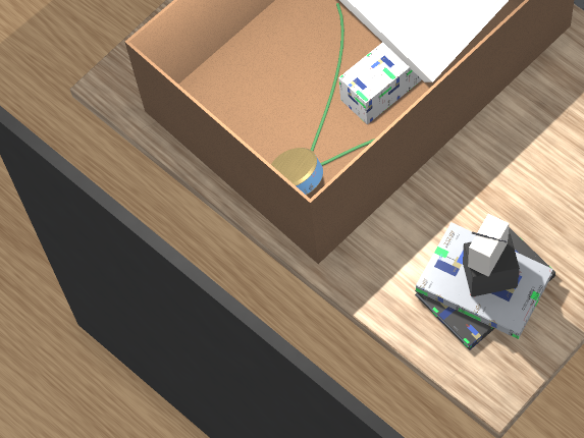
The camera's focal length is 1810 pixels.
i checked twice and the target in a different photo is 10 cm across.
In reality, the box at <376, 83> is 11 cm wide.
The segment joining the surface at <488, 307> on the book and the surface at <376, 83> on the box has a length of 41 cm.
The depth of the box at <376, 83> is 289 cm.
